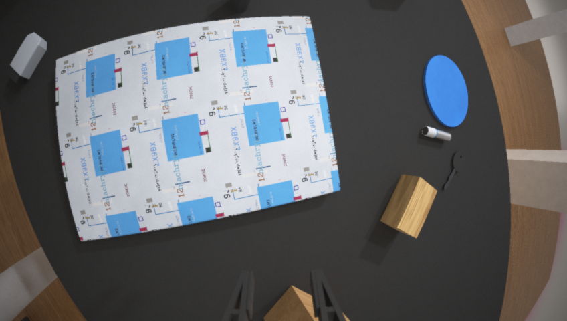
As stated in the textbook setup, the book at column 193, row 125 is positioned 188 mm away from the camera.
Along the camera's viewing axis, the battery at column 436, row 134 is 262 mm out.
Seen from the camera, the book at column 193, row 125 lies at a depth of 188 mm.
